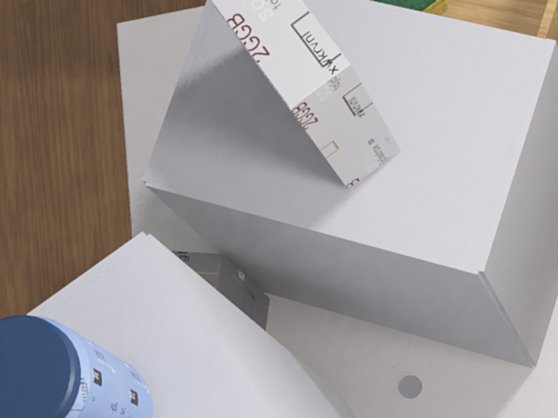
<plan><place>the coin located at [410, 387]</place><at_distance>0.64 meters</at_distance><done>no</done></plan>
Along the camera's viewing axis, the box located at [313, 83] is 1.28 meters out.
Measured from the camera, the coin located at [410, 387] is 1.81 meters away.
